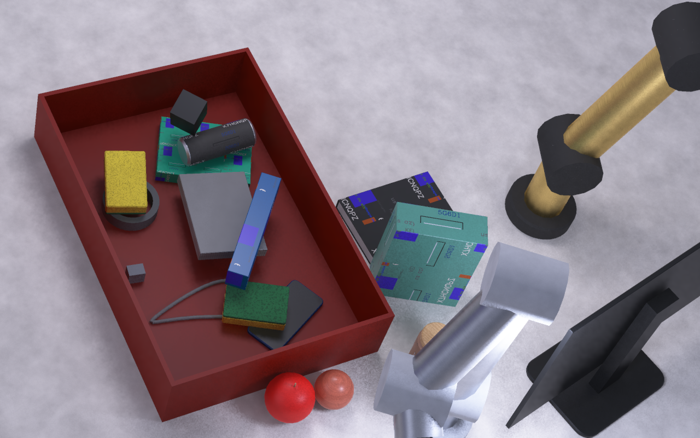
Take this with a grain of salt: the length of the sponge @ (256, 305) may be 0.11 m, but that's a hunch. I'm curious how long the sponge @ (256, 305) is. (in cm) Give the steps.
Depth ≈ 257.2 cm
Edge pixels: (224, 300), (287, 308)
Size in pixels = √((287 - 224)² + (308 - 300)²) = 64 px
Focal length ≈ 1530 px
Real size = depth · size in pixels / focal length = 257.2 · 64 / 1530 = 10.8 cm
